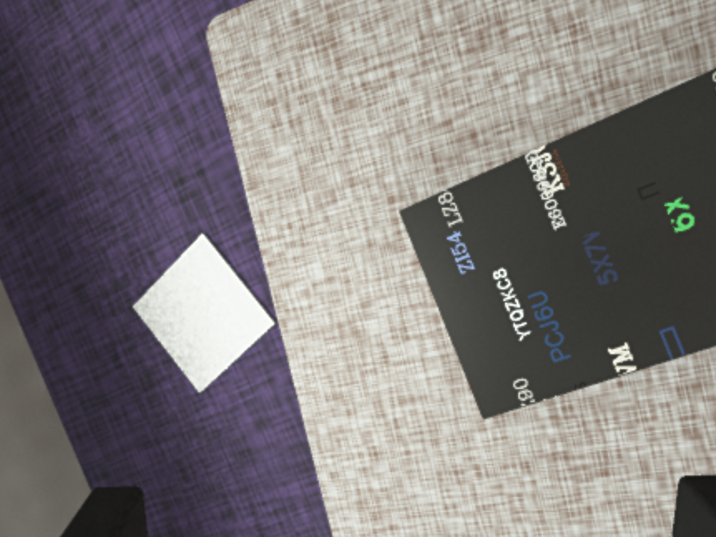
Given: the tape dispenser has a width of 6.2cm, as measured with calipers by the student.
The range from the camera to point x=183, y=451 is 45.8cm.
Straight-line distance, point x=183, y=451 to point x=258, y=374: 8.2cm.
